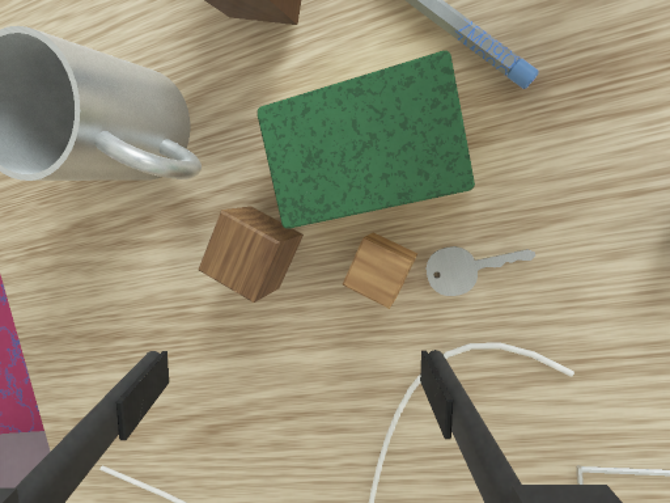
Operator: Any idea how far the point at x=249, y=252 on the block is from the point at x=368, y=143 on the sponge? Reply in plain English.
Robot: The distance from the point at x=249, y=252 on the block to the point at x=368, y=143 on the sponge is 8.6 centimetres.
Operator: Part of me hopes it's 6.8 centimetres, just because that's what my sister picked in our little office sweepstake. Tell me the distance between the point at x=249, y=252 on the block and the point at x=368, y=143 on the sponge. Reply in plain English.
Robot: Straight-line distance, the point at x=249, y=252 on the block to the point at x=368, y=143 on the sponge: 8.6 centimetres.
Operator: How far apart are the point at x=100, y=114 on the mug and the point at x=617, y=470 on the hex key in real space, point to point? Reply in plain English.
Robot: Measured point to point, the point at x=100, y=114 on the mug and the point at x=617, y=470 on the hex key are 32.3 centimetres apart.
